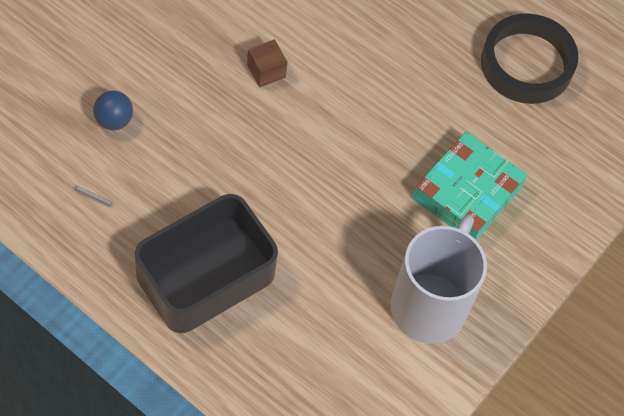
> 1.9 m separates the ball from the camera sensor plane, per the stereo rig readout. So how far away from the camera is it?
1.9 m
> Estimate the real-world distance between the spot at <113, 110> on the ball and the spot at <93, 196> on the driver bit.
0.12 m
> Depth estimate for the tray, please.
1.84 m
